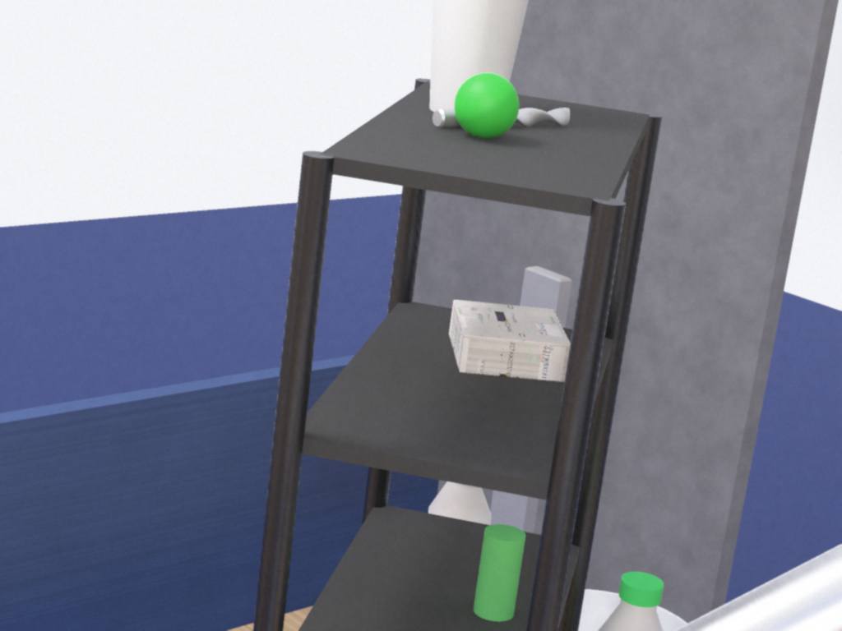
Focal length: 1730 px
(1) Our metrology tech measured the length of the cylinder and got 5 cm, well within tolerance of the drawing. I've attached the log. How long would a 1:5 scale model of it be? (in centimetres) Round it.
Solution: 1 cm
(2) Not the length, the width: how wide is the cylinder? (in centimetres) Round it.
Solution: 2 cm
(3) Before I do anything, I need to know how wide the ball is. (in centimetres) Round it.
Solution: 3 cm
